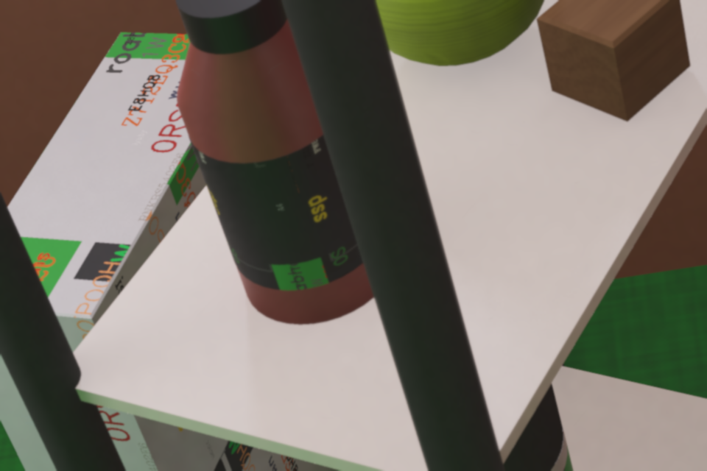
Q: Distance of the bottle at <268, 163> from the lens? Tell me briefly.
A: The depth is 60.8 centimetres.
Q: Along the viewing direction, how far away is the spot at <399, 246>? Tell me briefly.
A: I'd estimate 51 centimetres.
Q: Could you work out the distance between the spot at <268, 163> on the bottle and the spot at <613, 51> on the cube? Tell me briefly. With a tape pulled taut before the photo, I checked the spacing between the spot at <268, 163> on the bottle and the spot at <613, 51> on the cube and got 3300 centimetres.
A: That 3300 centimetres doesn't fit this picture. I'd estimate 12.8 centimetres.
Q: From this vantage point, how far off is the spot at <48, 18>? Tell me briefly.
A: 135.1 centimetres.
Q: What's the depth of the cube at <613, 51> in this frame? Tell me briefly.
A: The depth is 66.8 centimetres.
